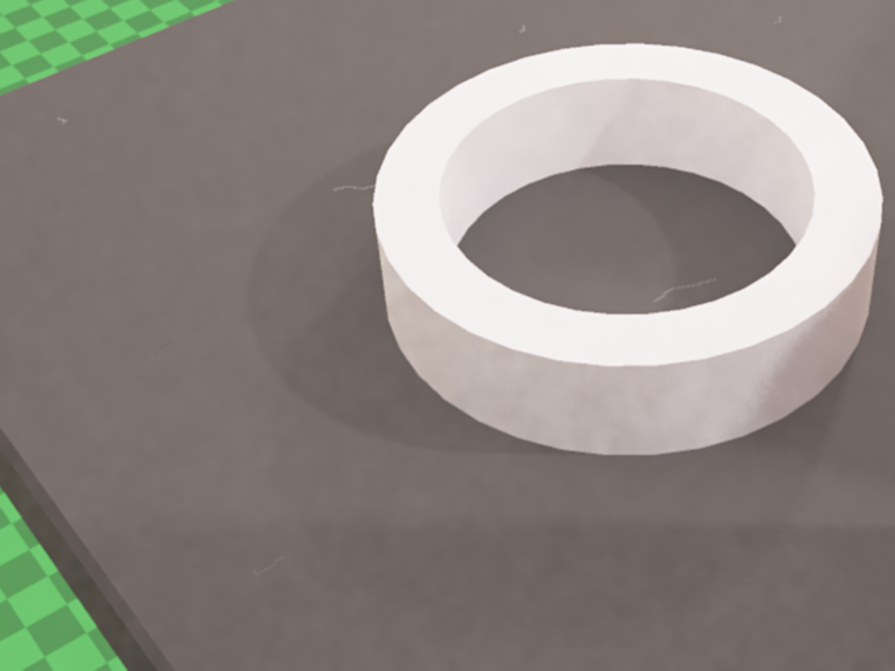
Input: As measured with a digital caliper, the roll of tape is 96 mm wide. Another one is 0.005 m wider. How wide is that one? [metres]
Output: 0.101 m.
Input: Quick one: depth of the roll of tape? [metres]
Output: About 0.294 m.
